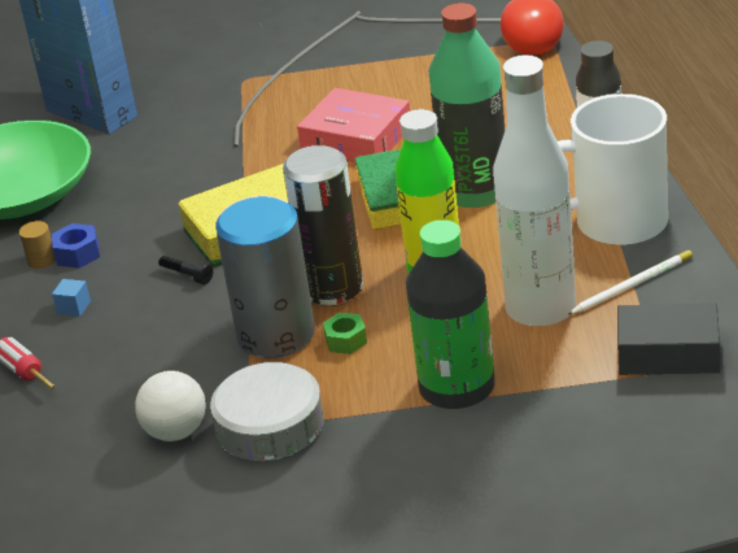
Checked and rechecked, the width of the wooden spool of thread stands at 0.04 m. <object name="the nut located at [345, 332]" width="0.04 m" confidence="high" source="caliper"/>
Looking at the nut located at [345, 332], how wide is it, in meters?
0.04 m
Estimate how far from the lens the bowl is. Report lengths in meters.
Approx. 2.24 m
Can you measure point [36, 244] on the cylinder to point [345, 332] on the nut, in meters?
Approx. 0.4 m
